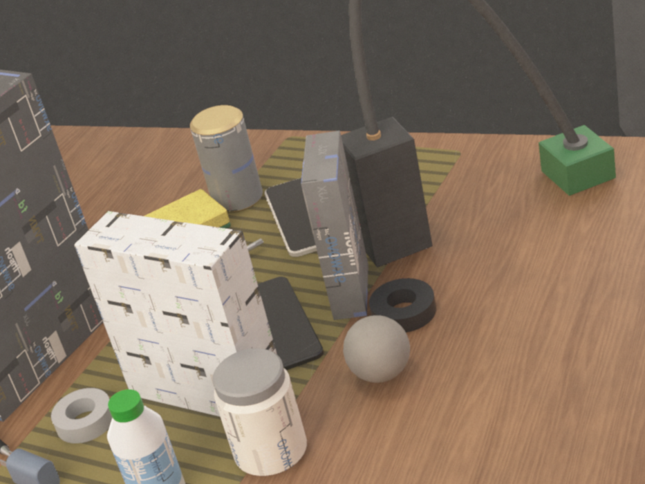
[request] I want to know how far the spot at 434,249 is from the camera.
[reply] The spot at 434,249 sits about 140.4 cm away.
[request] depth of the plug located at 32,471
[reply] The depth is 117.6 cm.
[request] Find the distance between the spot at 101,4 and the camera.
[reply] Close to 423.3 cm.
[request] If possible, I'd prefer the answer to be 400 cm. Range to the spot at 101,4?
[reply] I'd say 423.3 cm.
